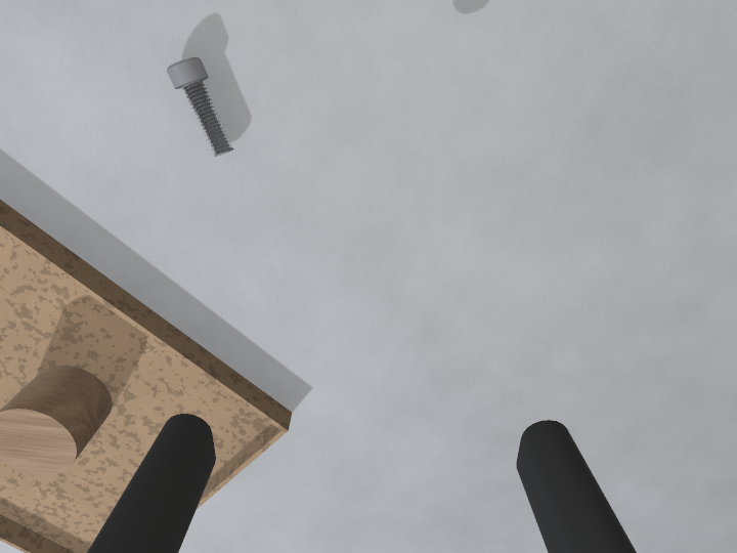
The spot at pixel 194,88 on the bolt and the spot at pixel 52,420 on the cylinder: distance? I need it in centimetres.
Somewhere around 14.4 cm.
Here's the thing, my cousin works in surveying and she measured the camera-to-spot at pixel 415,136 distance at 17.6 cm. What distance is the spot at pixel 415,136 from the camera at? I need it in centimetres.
17.6 cm, as you mentioned.
